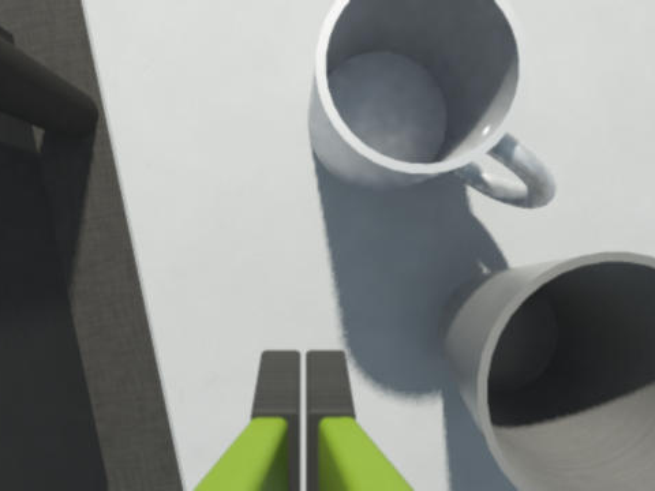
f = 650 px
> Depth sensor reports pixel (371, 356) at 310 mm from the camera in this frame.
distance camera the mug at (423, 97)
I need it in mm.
about 305 mm
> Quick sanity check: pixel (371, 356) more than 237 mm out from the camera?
yes
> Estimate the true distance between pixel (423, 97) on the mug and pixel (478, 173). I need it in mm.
about 49 mm
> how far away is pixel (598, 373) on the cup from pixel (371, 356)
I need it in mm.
about 99 mm
